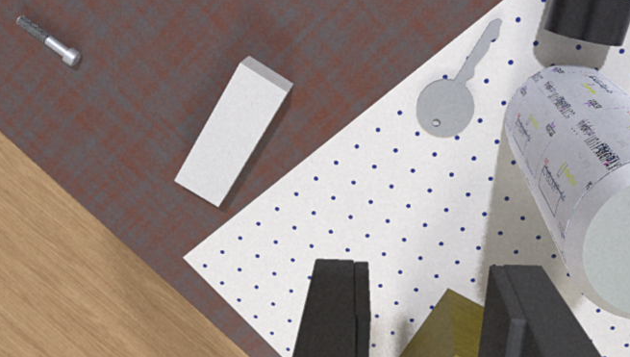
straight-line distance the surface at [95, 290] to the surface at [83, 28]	103 cm
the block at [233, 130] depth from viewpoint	31 cm
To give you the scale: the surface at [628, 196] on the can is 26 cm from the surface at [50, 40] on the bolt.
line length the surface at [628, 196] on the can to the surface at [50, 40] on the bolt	26 cm
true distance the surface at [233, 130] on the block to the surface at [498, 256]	15 cm
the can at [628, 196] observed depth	17 cm
